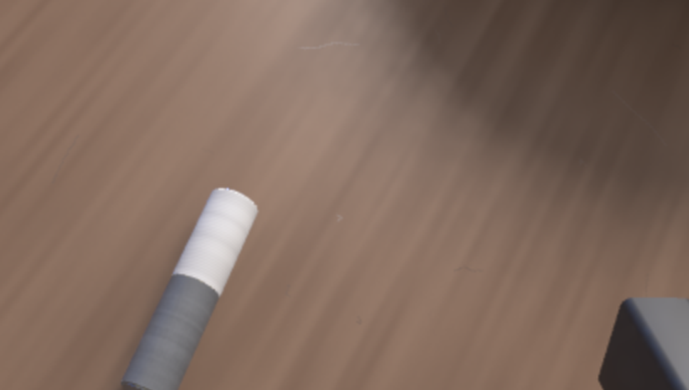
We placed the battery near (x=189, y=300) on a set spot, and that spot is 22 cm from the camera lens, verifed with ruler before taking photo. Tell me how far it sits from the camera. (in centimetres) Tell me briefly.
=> No need to estimate: it's 22 cm.
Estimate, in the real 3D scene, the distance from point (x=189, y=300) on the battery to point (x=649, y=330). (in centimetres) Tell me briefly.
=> I get 11 cm.
